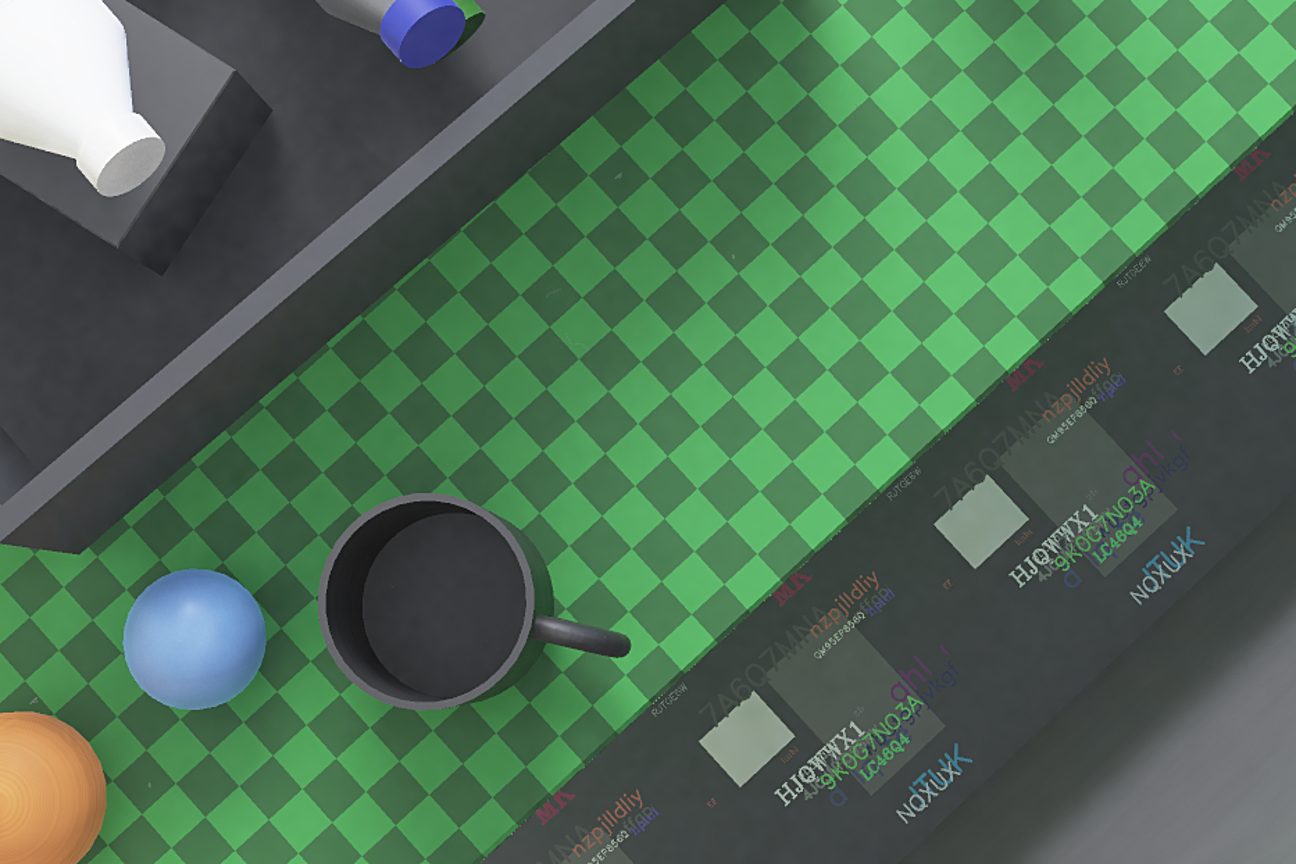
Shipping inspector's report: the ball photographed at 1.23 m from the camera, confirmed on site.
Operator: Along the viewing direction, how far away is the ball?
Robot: 1.23 m
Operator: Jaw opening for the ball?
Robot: 0.06 m
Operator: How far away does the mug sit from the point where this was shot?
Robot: 1.29 m
